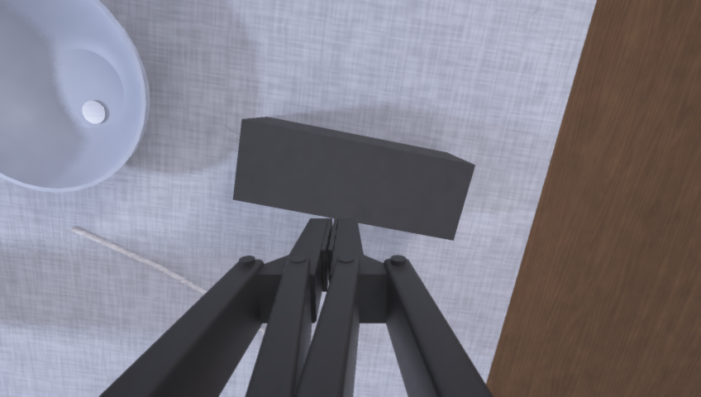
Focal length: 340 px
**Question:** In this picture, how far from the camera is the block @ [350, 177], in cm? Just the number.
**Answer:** 23.9

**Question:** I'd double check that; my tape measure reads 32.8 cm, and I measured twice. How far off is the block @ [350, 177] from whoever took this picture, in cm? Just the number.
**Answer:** 32.8

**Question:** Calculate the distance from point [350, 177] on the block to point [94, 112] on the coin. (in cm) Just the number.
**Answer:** 31.9

